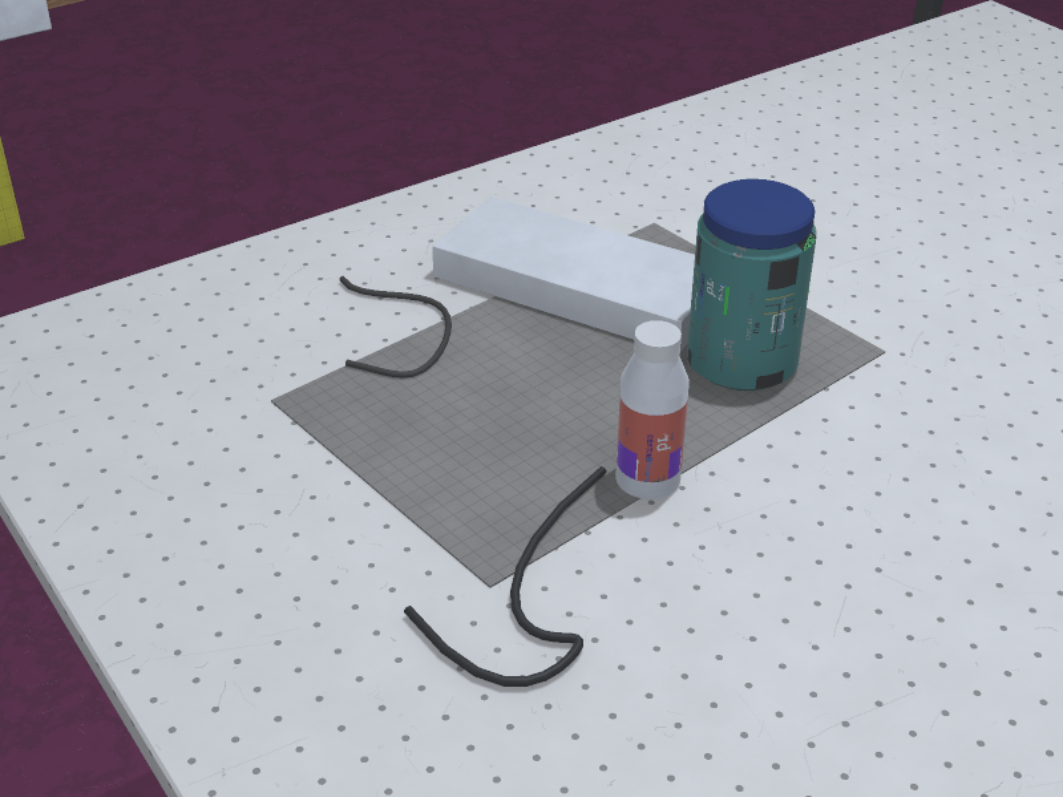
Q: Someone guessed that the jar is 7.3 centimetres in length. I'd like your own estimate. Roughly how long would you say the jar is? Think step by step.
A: Distance from the camera ≈ 107.9 cm
Opposite edges: (739, 390), (762, 180)
Apparent size = √((762 - 739)² + (390 - 180)²) = 211 px
Focal length ≈ 1470 px
True size = distance from the camera · apparent size / focal length = 107.9 · 211 / 1470 = 15.5 cm
